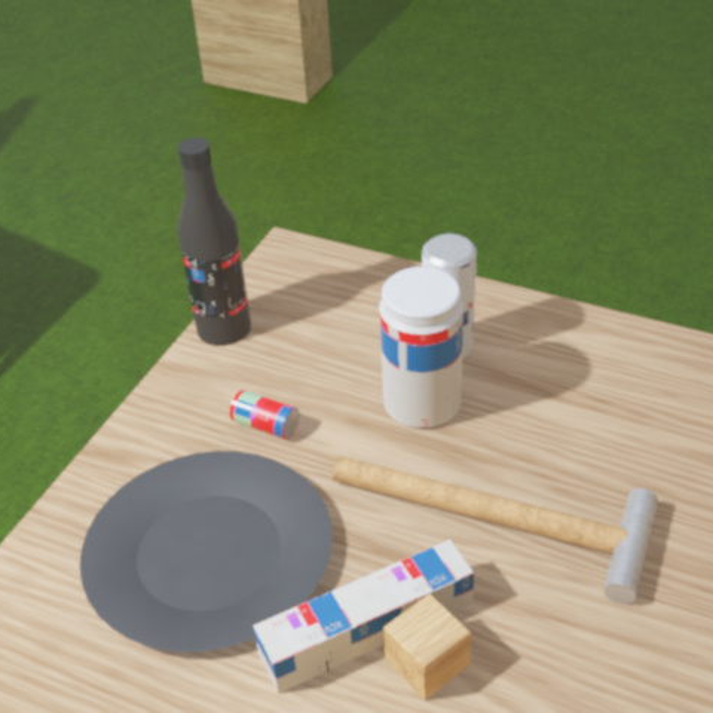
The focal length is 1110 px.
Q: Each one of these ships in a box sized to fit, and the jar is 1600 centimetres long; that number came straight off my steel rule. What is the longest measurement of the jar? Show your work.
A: 1600 centimetres can't be right, so I'll go by the picture.
Distance ~ 106.5 cm
Edge pixels: (421, 268), (421, 427)
Apparent span = 427 - 268 = 159 px
Actual span = distance * apparent span / focal length = 106.5 * 159 / 1110 = 15.3 cm
